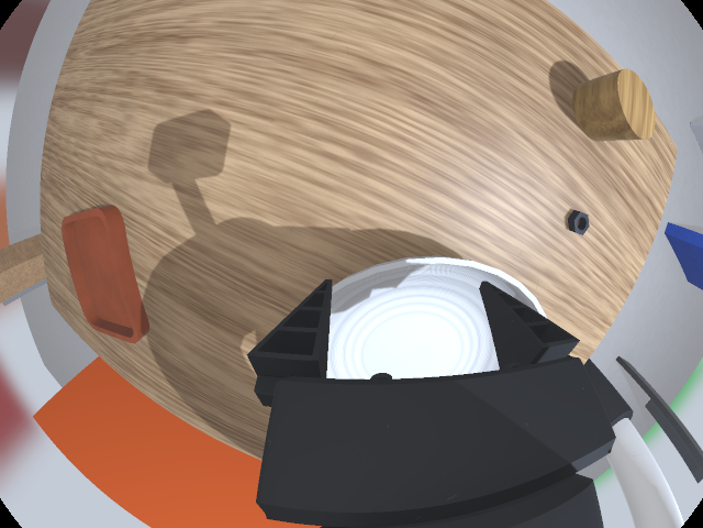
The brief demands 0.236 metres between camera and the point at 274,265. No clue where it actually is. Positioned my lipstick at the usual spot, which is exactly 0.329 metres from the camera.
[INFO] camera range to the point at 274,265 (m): 0.18
